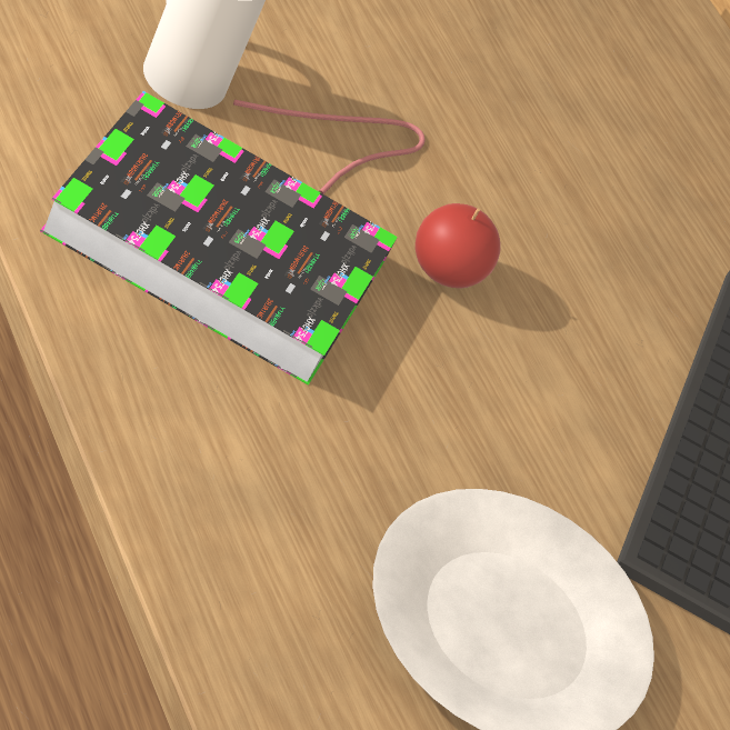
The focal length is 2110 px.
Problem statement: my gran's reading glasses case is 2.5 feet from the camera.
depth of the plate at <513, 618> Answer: 4.6 feet
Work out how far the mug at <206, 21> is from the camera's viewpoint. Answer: 5.1 feet
